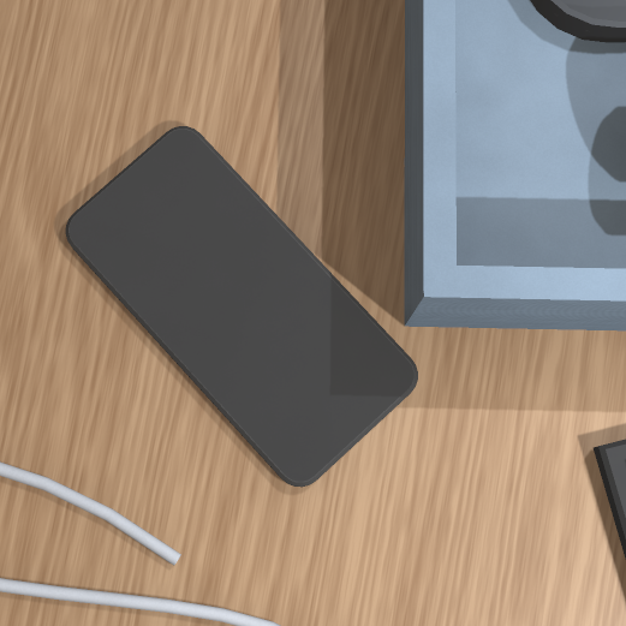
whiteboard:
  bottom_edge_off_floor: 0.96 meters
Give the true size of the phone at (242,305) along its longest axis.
Around 0.153 meters.
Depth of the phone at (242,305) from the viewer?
Around 0.632 meters.
